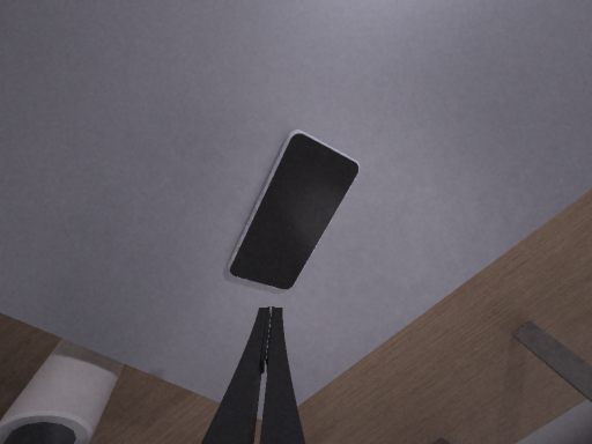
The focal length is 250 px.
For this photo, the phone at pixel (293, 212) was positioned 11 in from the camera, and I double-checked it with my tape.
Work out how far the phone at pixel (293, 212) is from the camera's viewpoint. 11 in
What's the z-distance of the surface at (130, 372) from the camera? 60.4 in
